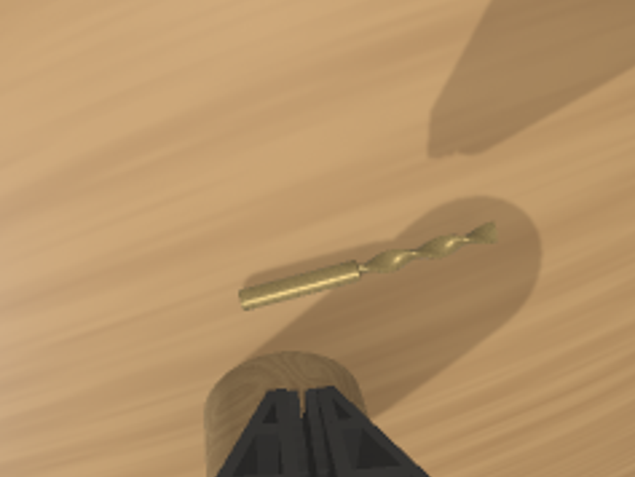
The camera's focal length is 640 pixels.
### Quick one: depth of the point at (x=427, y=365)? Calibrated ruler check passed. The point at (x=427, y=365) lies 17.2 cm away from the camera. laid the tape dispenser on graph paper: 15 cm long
17.2 cm

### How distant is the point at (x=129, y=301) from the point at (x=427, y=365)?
8.2 cm

